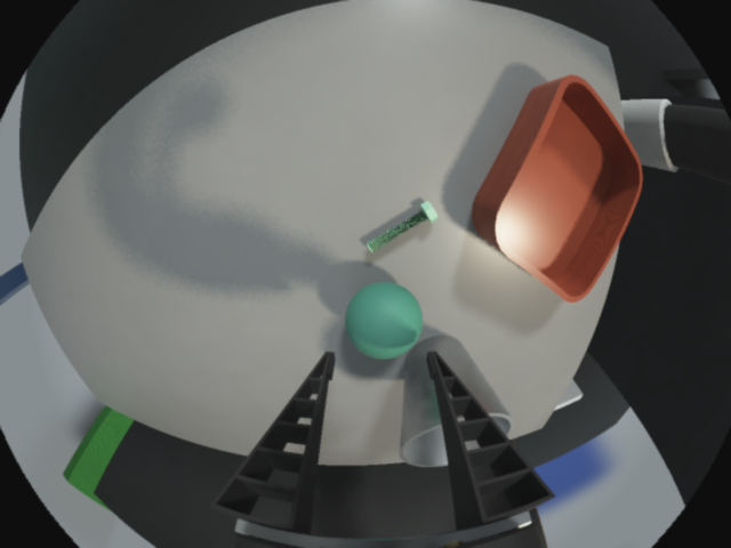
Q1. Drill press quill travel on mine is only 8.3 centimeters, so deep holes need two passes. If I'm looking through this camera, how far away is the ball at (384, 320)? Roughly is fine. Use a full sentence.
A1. The z-distance from the camera to the ball at (384, 320) is 14 centimeters.

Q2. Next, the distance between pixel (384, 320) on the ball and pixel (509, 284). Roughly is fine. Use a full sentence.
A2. Measured point to point, pixel (384, 320) on the ball and pixel (509, 284) are 12 centimeters apart.

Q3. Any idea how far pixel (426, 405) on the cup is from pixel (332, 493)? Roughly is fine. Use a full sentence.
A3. The distance from pixel (426, 405) on the cup to pixel (332, 493) is 51 centimeters.

